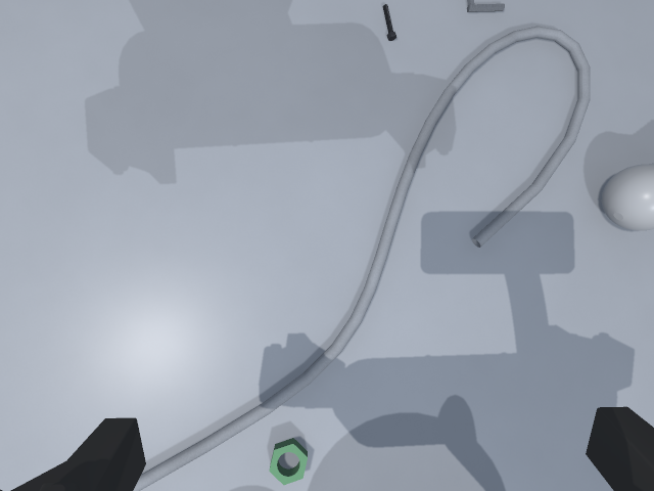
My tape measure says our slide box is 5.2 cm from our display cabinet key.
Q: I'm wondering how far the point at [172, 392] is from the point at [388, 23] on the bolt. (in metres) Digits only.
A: 0.226
